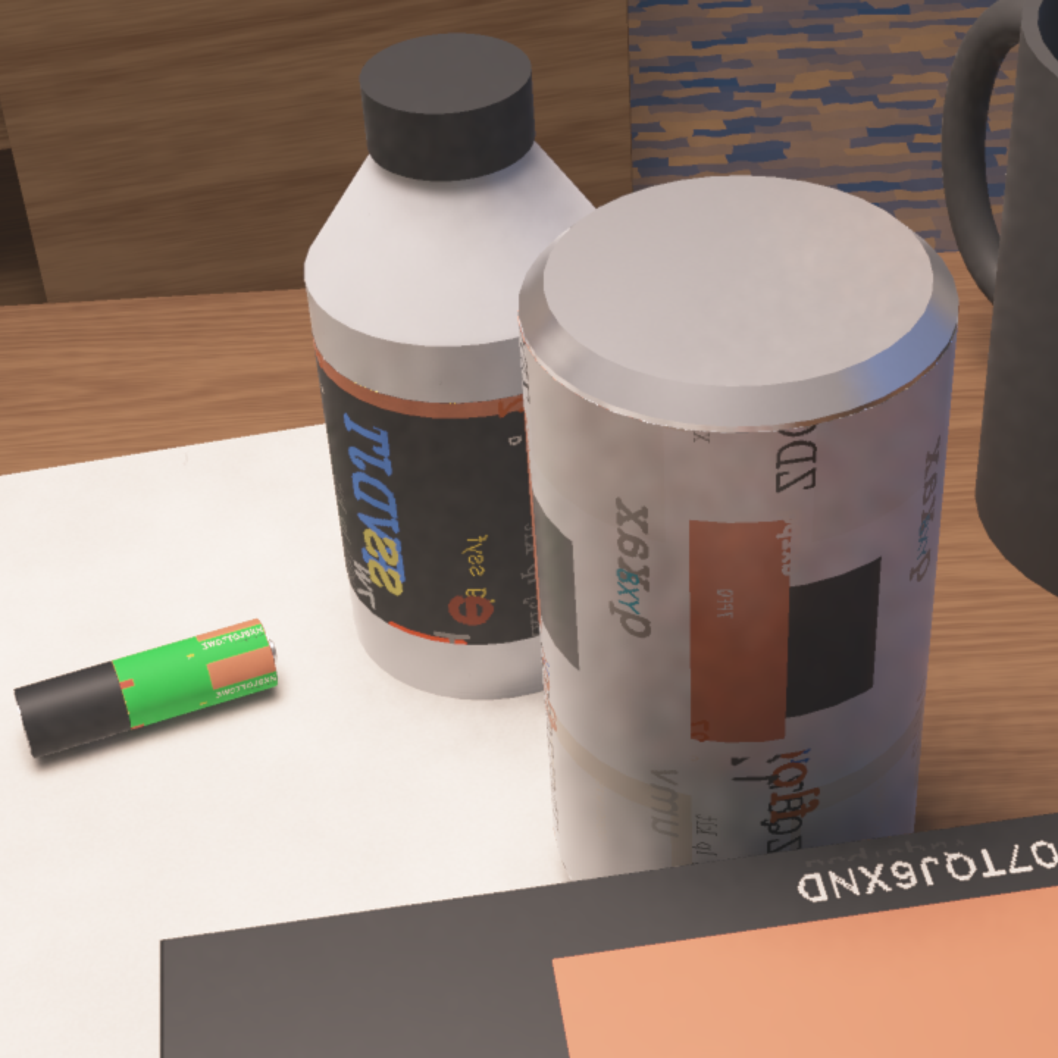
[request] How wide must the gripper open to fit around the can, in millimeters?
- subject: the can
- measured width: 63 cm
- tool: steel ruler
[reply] That 63 cm doesn't fit this picture. I'd estimate 63 mm.
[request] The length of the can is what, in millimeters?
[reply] Around 109 mm
